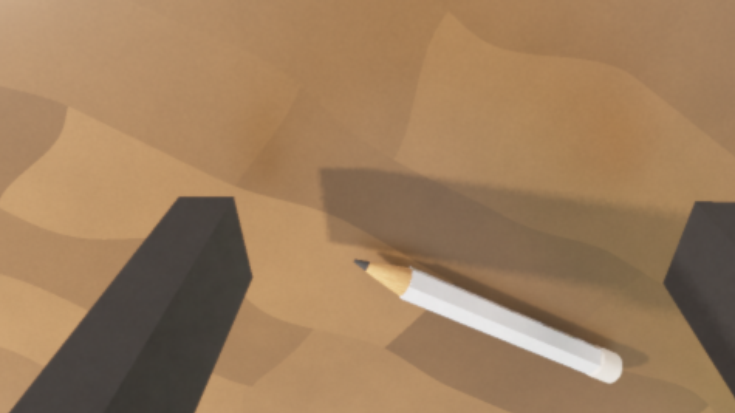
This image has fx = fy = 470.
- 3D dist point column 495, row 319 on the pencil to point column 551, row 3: 0.087 metres
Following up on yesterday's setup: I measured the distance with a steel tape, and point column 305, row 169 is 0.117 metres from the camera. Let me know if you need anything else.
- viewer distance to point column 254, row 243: 0.132 metres
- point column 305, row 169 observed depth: 0.117 metres
